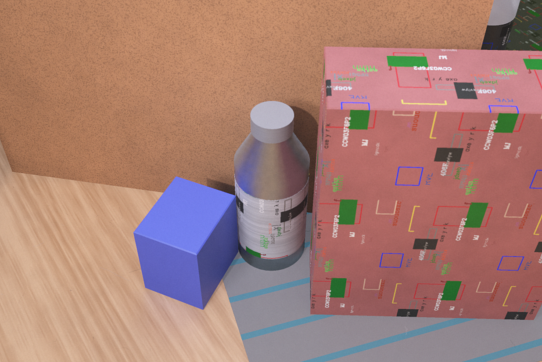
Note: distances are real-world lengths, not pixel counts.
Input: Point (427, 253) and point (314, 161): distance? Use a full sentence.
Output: A string stretched from point (427, 253) to point (314, 161) would measure 128 millimetres.
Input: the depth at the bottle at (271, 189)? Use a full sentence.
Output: The distance between the lens and the bottle at (271, 189) is 478 millimetres.
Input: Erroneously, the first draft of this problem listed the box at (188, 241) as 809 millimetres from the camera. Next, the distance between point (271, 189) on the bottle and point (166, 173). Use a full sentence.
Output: The direct distance between point (271, 189) on the bottle and point (166, 173) works out to 143 millimetres.
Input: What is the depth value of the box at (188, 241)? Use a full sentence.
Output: Measured from the camera, the box at (188, 241) is 477 millimetres away.
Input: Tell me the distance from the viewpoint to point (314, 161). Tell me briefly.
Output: In camera coordinates, point (314, 161) has a depth of 545 millimetres.
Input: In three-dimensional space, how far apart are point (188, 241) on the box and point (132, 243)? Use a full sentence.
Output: Between point (188, 241) on the box and point (132, 243), the distance is 105 millimetres.
